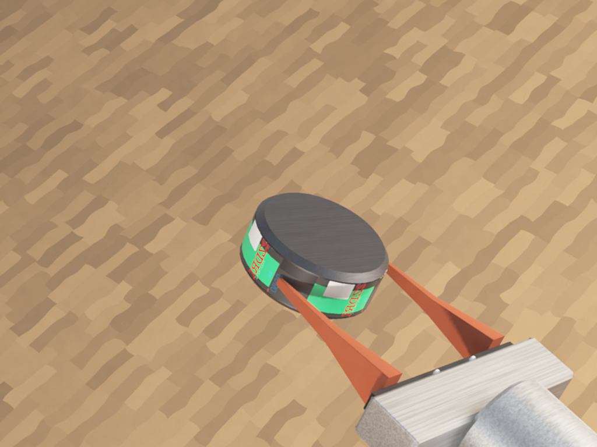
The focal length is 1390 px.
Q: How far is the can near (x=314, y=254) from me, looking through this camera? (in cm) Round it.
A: roughly 79 cm
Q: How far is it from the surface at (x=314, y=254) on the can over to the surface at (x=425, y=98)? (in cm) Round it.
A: roughly 189 cm
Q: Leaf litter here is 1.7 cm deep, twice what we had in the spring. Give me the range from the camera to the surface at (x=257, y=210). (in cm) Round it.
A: roughly 82 cm
